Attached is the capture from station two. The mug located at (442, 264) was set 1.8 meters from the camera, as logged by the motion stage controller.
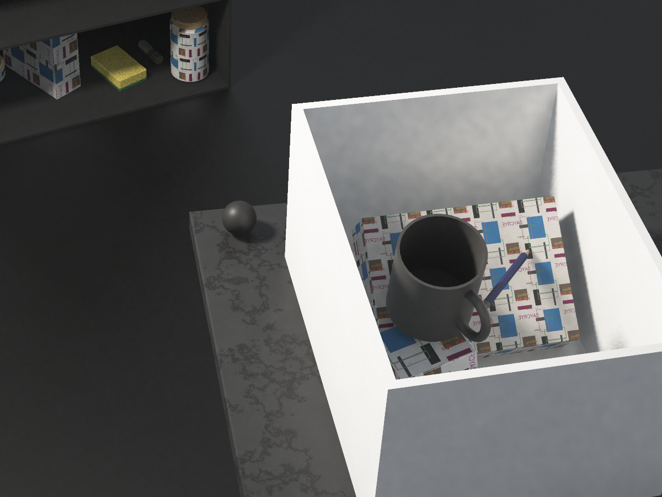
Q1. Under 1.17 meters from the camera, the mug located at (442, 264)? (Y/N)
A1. N.

